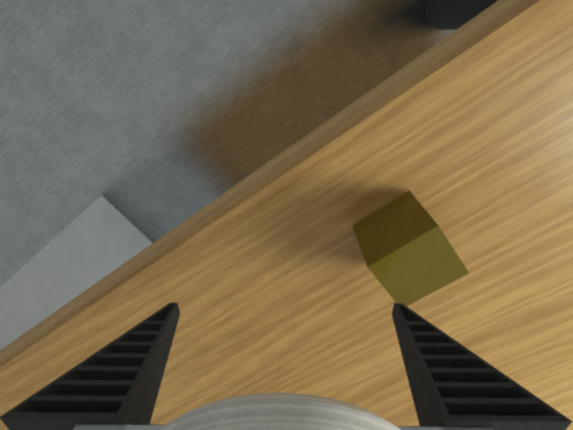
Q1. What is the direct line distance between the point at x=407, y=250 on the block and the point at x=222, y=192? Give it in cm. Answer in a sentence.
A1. The point at x=407, y=250 on the block and the point at x=222, y=192 are 89.5 centimetres apart.

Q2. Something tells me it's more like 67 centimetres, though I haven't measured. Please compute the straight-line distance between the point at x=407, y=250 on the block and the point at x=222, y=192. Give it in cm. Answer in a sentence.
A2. From the point at x=407, y=250 on the block to the point at x=222, y=192 it is 89.5 centimetres.

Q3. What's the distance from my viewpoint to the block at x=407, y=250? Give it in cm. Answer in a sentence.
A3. The camera sees the block at x=407, y=250 at a depth of 14.1 centimetres.

